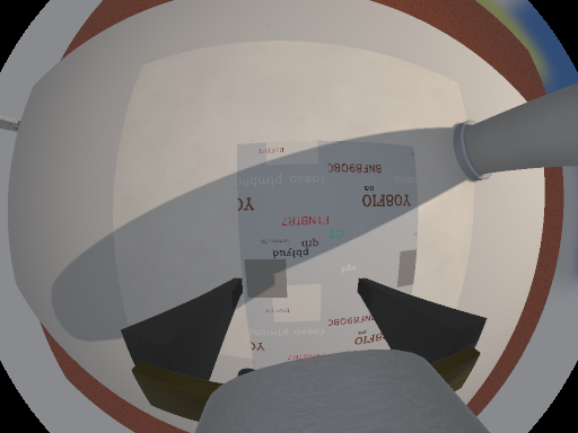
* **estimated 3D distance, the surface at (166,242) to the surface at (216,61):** 9.7 inches.
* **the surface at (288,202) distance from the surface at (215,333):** 6.1 inches.
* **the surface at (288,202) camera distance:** 8.2 inches.
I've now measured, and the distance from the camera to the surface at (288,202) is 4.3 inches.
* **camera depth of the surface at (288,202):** 4.3 inches.
